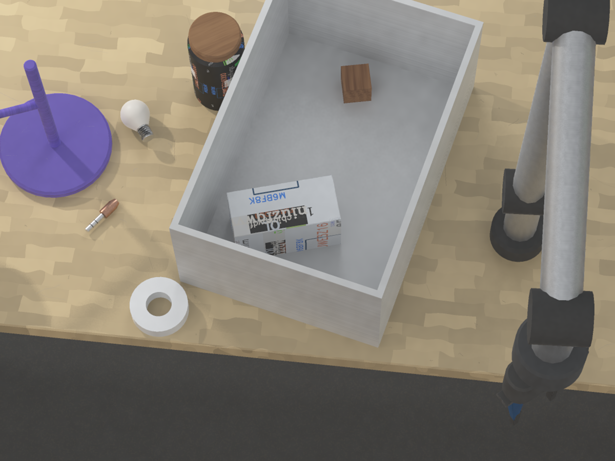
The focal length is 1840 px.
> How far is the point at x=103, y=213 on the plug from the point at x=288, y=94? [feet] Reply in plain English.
About 1 ft, straight-line.
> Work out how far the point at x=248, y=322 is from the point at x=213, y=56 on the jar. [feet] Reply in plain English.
About 1 ft, straight-line.
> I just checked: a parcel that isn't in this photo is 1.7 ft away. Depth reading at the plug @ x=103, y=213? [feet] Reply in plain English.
Maybe 8 ft.
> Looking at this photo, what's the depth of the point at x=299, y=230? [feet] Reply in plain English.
The point at x=299, y=230 sits about 7 ft away.
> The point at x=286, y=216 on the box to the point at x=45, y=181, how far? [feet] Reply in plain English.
1 ft
